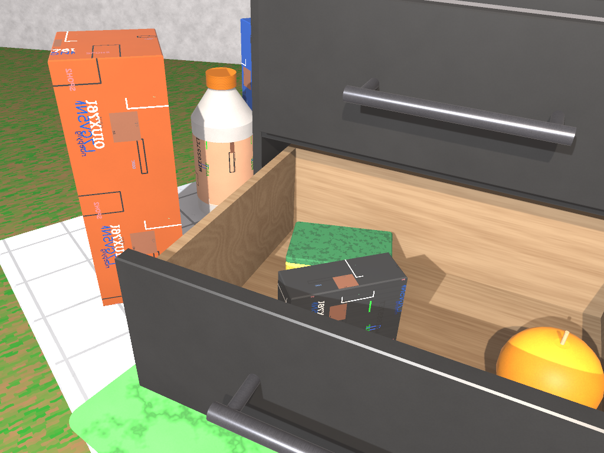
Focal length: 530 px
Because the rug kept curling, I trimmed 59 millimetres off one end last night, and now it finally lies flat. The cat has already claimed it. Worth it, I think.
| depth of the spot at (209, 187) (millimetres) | 559 |
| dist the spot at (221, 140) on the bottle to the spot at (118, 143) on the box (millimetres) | 156 |
